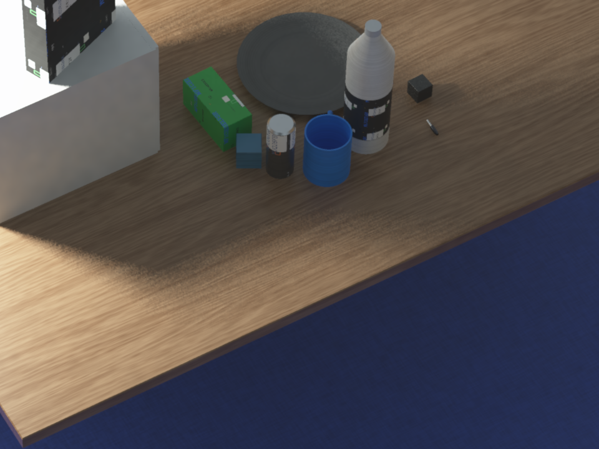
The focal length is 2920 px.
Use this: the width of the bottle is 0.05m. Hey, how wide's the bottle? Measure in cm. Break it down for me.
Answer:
Actual size = 5.0 cm (your figure)
Answer: 5.0 cm
